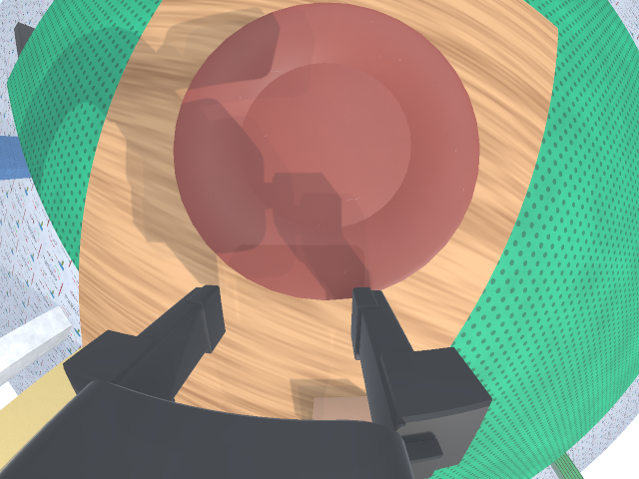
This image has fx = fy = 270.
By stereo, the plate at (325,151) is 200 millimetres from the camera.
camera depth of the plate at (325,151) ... 200 millimetres
